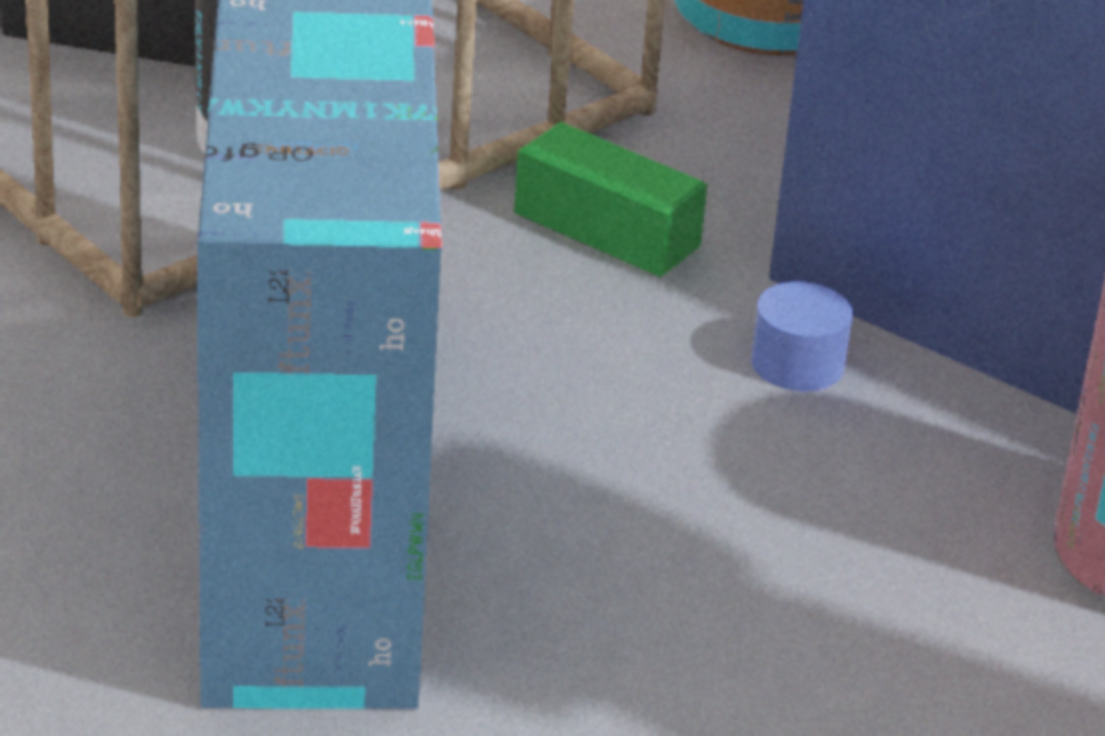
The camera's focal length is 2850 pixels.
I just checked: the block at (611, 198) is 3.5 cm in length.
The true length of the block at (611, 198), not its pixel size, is 3.5 cm.
